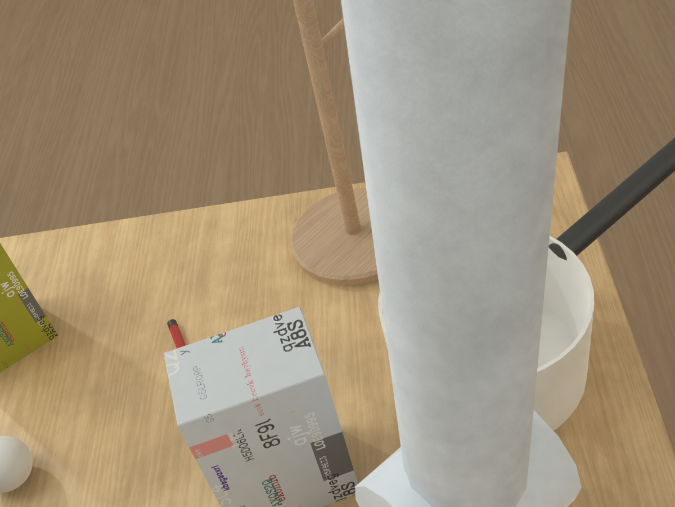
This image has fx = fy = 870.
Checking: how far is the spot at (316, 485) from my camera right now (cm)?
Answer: 66.9 centimeters.
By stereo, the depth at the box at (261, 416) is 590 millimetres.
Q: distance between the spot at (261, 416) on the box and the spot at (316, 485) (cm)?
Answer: 10.7 centimeters.
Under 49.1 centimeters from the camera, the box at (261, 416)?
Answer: No.
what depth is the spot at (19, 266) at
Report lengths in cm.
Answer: 95.6 centimeters.
